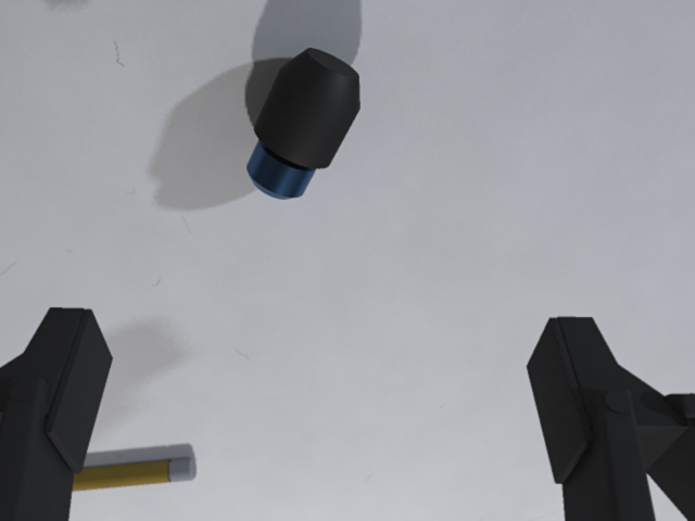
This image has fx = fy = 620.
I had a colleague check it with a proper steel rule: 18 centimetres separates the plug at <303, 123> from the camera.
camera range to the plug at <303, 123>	18 centimetres
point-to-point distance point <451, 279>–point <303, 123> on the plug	10 centimetres
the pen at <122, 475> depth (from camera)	29 centimetres
